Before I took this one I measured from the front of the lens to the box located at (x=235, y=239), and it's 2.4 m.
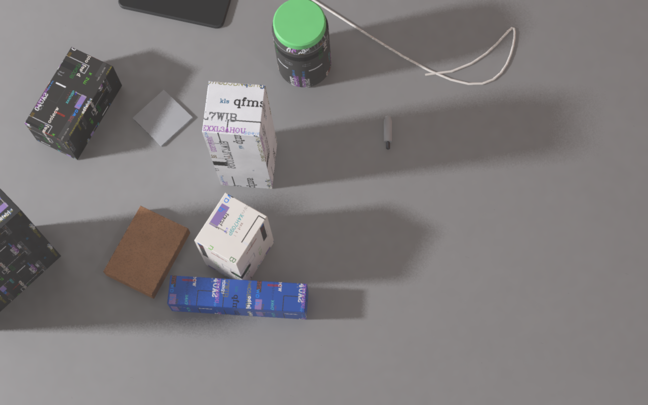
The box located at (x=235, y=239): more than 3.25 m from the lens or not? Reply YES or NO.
NO
